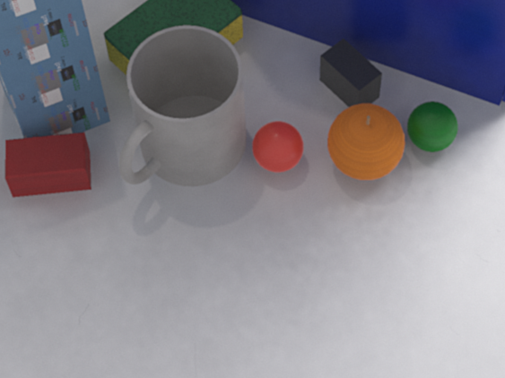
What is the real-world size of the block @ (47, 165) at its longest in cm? 6.8
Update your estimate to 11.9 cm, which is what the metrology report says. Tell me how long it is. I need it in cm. 11.9
